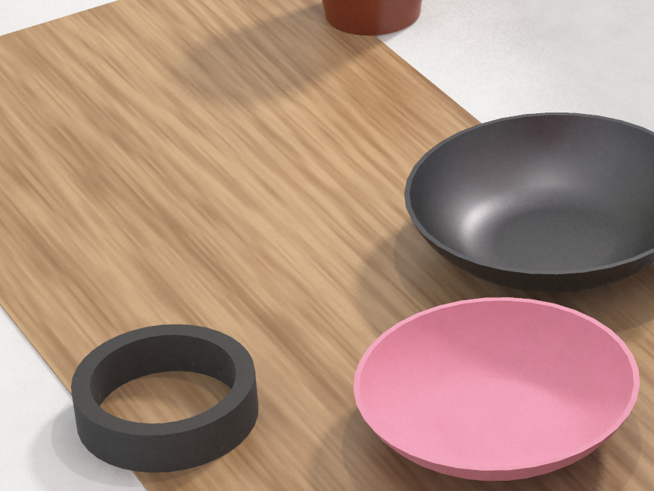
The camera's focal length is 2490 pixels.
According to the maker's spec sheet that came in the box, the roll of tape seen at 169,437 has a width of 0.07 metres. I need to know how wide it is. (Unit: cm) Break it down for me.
Actual size = 7.0 cm (from the question)
Answer: 7.0 cm
